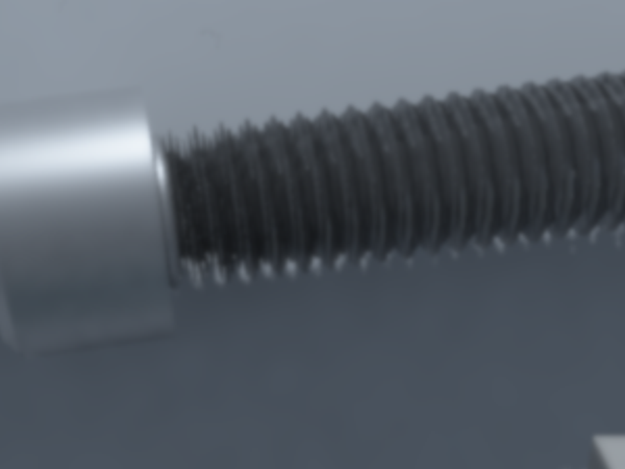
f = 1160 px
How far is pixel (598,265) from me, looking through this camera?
About 0.165 metres.
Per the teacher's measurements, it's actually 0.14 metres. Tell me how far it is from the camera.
The camera is 0.14 metres from pixel (598,265).
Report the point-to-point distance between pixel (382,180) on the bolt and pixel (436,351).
I get 0.029 metres.
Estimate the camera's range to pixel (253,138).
The camera is 0.116 metres from pixel (253,138).
